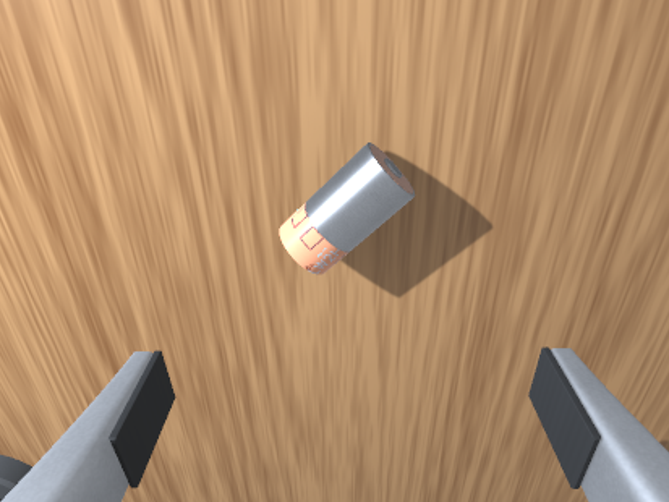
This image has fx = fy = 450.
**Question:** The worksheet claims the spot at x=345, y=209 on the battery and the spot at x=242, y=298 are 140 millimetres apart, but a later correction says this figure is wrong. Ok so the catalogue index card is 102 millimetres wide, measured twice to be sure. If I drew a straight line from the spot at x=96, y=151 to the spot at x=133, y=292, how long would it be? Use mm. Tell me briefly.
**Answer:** Somewhere around 86 millimetres.

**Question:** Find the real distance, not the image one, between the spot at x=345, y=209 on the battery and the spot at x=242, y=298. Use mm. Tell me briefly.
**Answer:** Just about 102 millimetres.

